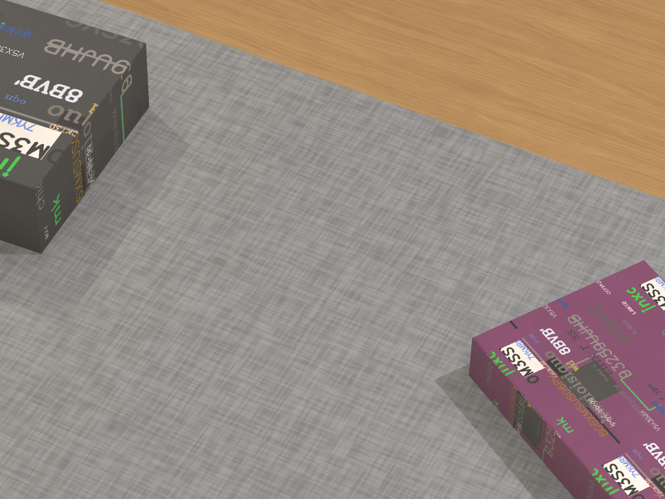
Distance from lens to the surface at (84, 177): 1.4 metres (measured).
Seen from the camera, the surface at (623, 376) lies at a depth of 1.3 metres.
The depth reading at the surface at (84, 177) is 1.4 metres.
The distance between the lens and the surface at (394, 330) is 1.3 metres.
